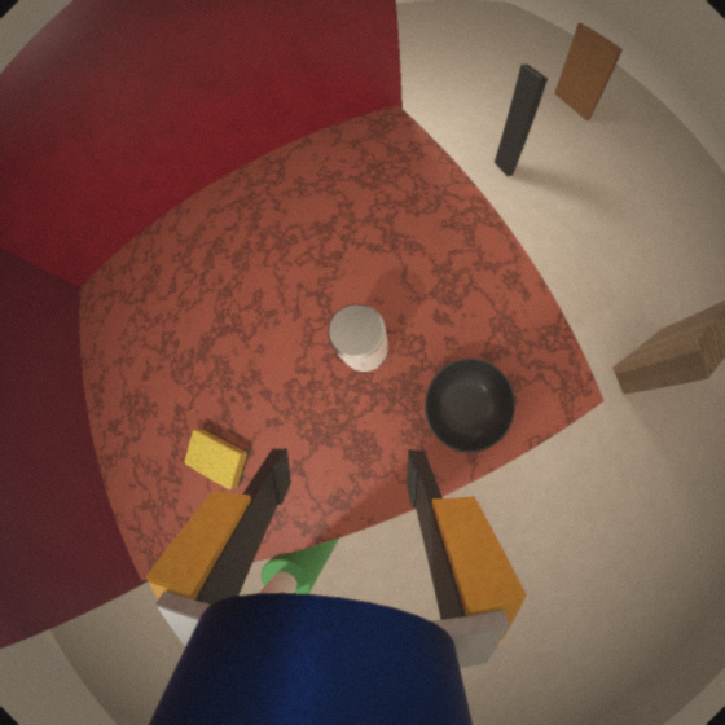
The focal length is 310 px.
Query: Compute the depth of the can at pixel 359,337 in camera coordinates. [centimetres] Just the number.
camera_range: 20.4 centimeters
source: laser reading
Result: 20.4
